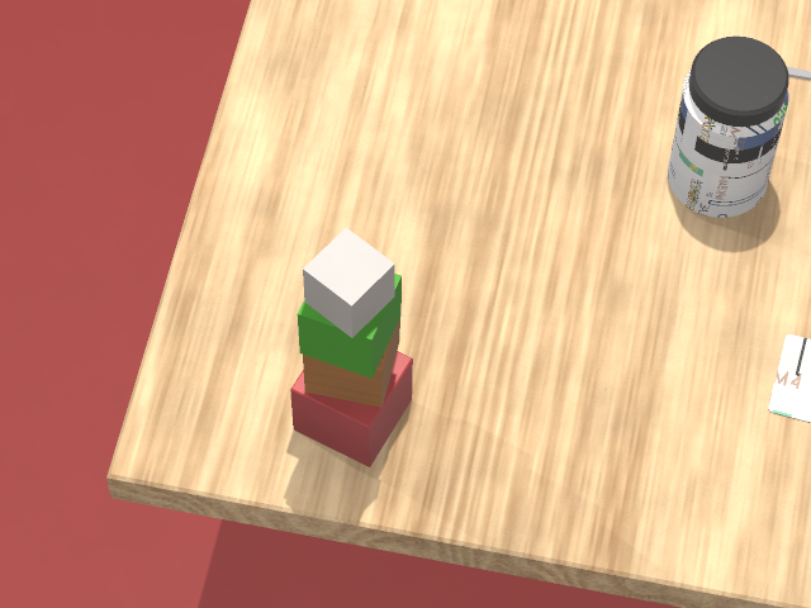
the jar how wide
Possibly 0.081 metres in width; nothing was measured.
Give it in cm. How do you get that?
Distance ≈ 135.1 cm
Edges: (678, 117), (778, 136)
Size in the image = √((778 - 678)² + (136 - 117)²) = 102 px
Focal length ≈ 2340 px
Physical size = distance · size in the image / focal length = 135.1 · 102 / 2340 = 5.9 cm
